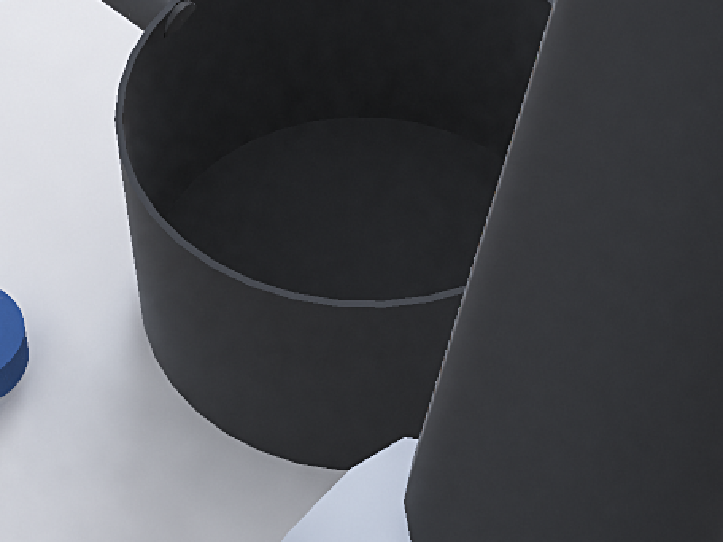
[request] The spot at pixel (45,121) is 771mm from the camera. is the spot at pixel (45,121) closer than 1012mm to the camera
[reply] Yes.
